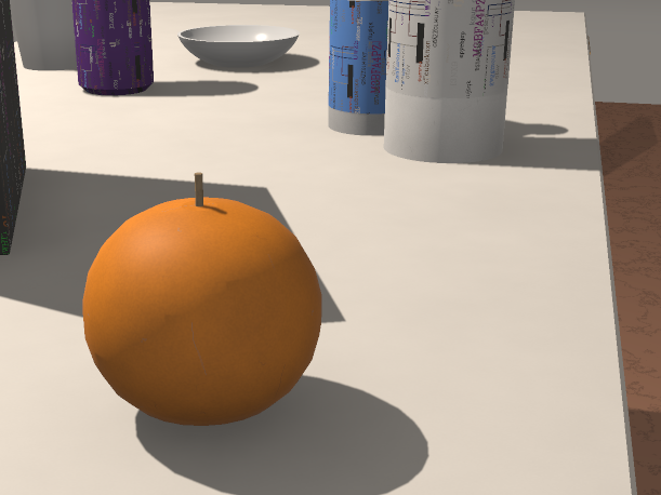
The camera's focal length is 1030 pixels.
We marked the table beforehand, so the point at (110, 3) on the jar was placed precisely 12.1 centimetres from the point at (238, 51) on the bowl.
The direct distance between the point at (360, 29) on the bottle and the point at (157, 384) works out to 34.7 centimetres.
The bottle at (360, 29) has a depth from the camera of 54.7 centimetres.
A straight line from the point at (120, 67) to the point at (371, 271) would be 34.5 centimetres long.
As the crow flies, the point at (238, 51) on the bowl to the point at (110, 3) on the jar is 12.1 centimetres.
